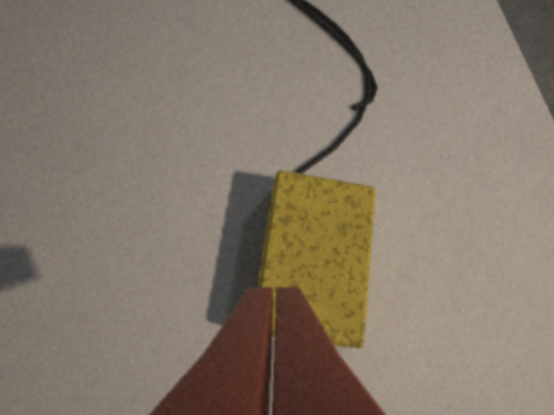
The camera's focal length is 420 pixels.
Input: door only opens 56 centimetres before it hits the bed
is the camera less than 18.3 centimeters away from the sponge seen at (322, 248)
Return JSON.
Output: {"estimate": false}
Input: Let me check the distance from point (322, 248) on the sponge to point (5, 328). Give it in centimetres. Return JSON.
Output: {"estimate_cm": 17.7}
